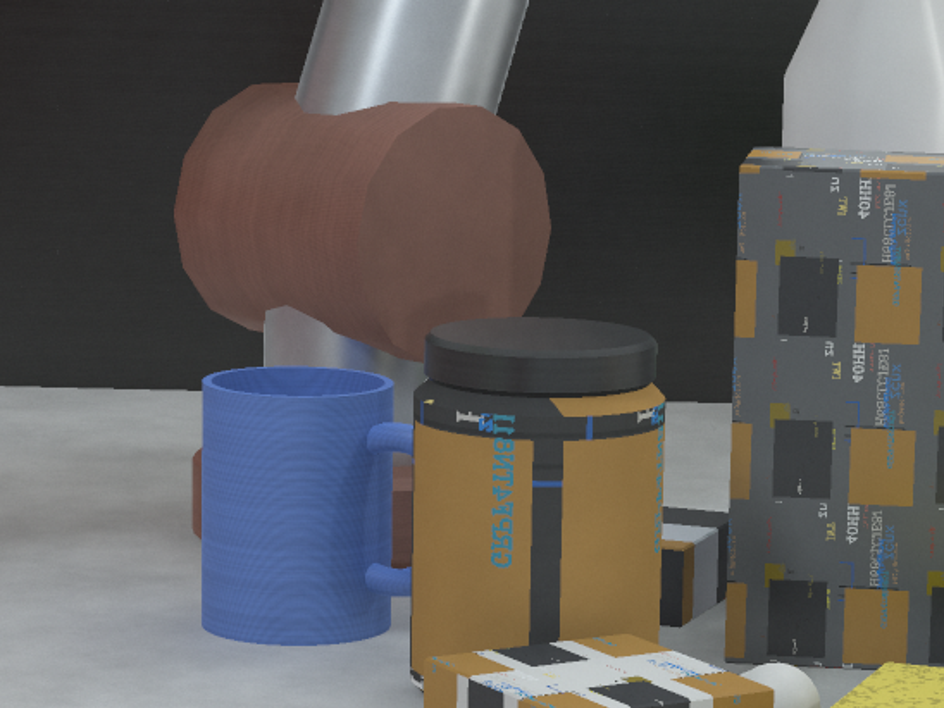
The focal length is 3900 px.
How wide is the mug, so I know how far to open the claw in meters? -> 0.06m.
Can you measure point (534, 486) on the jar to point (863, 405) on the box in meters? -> 0.14m.
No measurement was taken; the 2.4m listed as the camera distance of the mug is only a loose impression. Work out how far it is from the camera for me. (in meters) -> 1.32m.
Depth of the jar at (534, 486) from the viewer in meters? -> 1.22m.
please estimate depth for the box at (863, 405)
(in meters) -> 1.3m.
